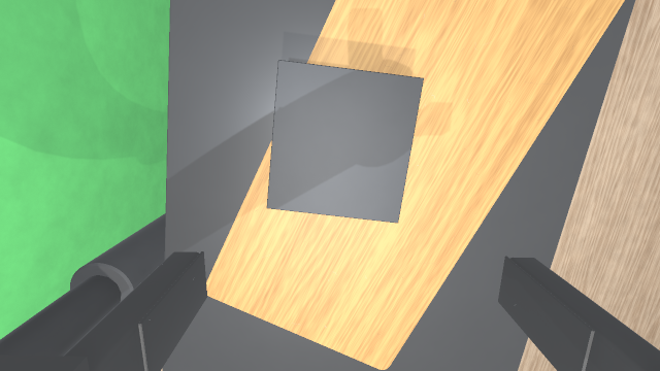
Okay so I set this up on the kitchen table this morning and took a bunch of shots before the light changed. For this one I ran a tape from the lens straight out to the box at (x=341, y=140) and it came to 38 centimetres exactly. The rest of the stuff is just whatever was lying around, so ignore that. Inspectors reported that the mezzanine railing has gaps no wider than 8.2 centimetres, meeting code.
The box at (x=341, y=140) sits 38 centimetres from the camera.
